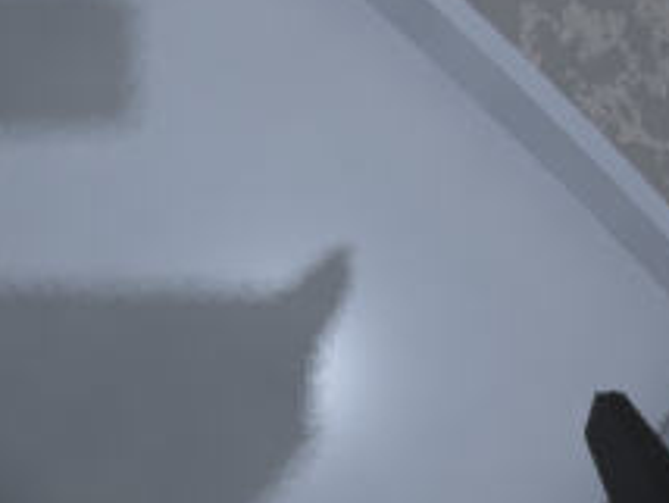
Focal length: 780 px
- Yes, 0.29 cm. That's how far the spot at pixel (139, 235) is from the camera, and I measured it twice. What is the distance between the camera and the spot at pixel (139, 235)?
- I think there's been a mix-up: it looks like 19.6 cm, not 0.29 cm.
